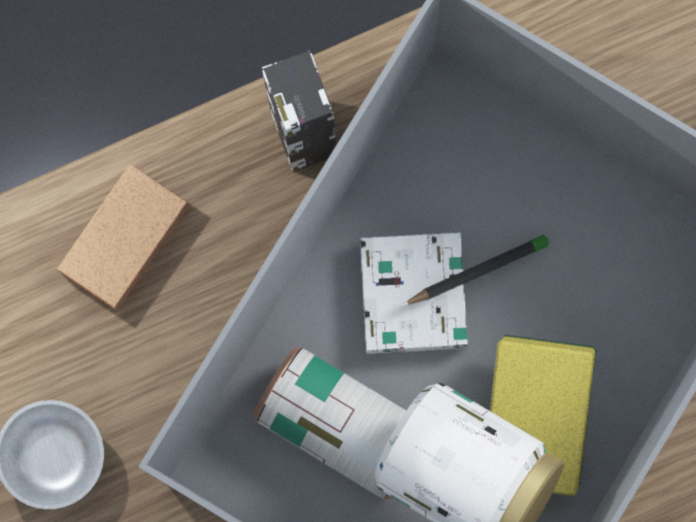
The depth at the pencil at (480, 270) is 2.04 m.
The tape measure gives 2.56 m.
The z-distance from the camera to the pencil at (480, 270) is 2.56 m.
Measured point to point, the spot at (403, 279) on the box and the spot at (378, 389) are 0.11 m apart.
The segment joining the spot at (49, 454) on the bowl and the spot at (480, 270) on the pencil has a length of 0.45 m.
